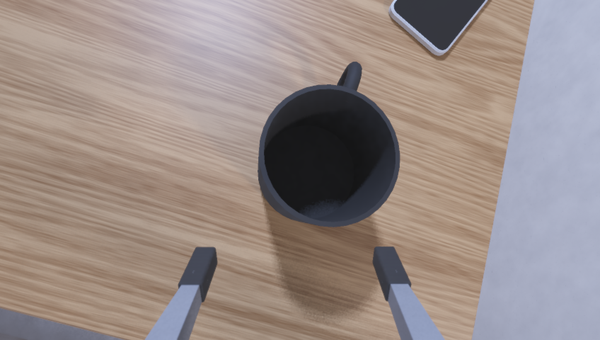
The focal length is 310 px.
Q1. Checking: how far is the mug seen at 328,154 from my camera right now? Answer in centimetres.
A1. 27.1 cm

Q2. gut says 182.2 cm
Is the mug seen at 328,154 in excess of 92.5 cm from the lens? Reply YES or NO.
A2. NO

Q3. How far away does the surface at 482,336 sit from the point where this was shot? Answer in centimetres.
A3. 65.8 cm

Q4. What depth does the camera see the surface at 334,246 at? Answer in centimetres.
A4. 26.5 cm

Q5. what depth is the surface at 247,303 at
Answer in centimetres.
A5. 24.8 cm

